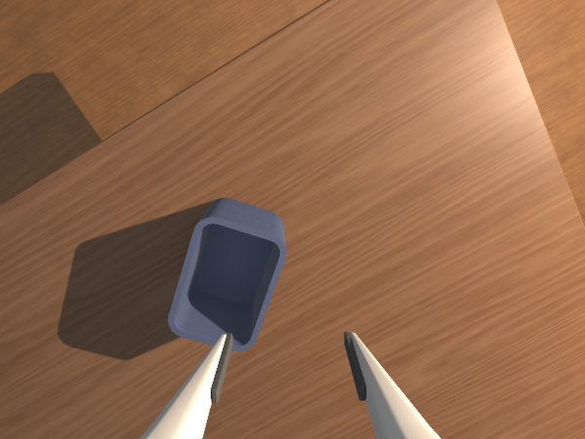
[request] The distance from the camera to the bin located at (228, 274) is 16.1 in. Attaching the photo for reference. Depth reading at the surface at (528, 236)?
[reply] 16.5 in
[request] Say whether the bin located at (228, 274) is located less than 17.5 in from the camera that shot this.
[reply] Yes
